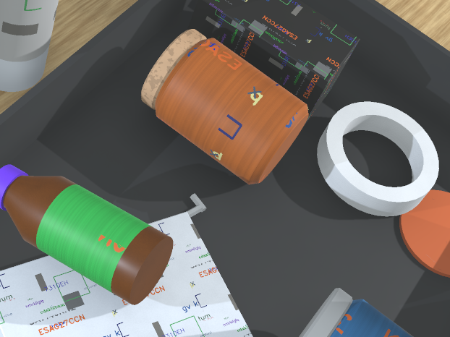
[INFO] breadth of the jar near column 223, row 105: 8cm
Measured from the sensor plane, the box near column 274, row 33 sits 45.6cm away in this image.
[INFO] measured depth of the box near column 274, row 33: 45.6cm
